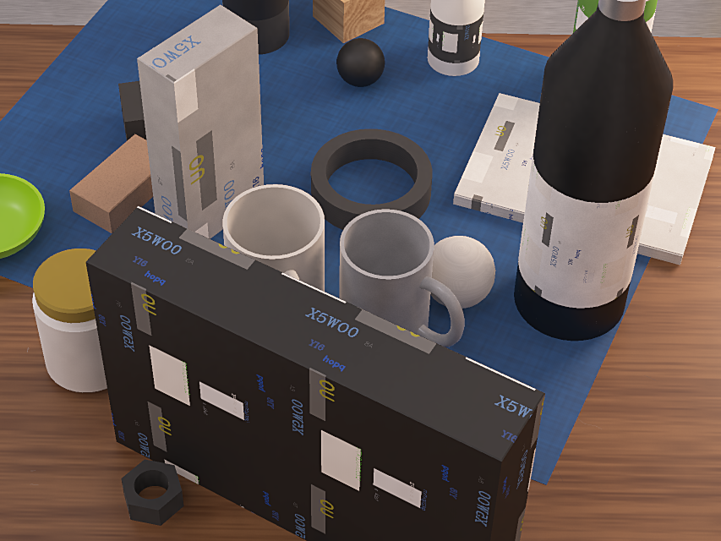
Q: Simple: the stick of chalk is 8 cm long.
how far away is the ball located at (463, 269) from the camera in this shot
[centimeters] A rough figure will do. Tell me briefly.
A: Roughly 122 cm from the viewpoint.
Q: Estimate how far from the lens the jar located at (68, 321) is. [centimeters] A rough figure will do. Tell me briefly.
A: 113 cm.
